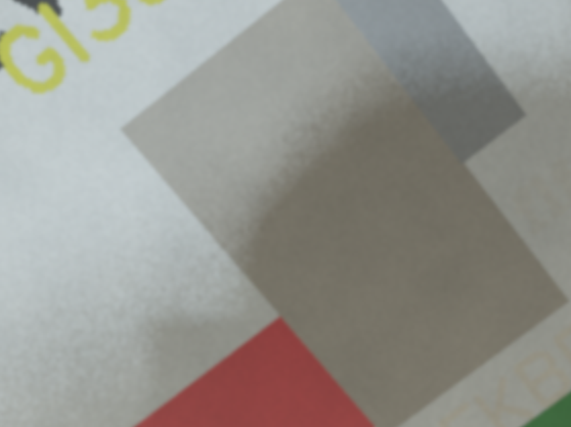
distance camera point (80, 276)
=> 13.5cm
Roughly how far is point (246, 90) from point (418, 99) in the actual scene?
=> 2.3cm
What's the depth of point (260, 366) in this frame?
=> 13.7cm
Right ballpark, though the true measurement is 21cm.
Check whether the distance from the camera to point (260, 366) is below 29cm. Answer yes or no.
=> yes
